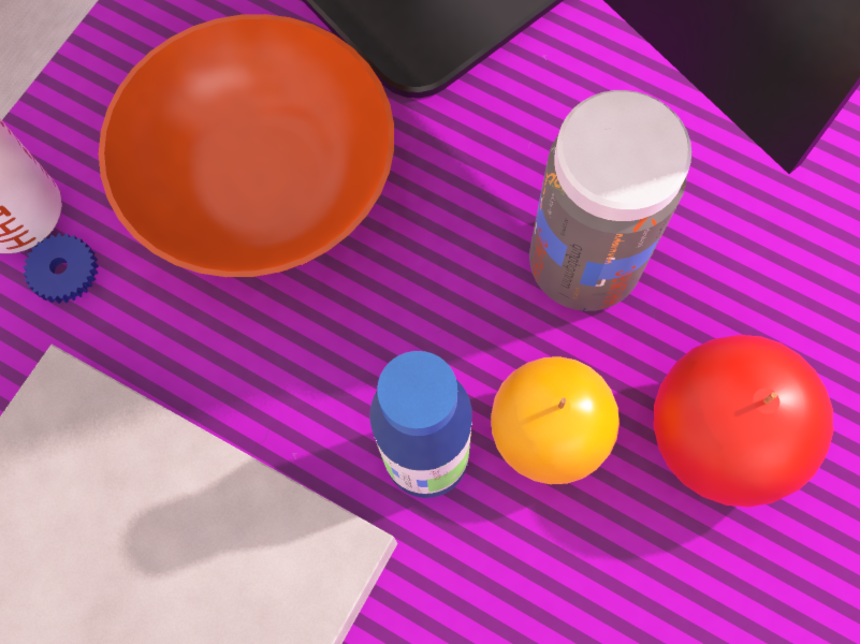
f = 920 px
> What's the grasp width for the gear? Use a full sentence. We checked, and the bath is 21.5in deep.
The gear measures 1.4in across.
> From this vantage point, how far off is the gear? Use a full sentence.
Seen from the camera, the gear lies at a depth of 19.3in.
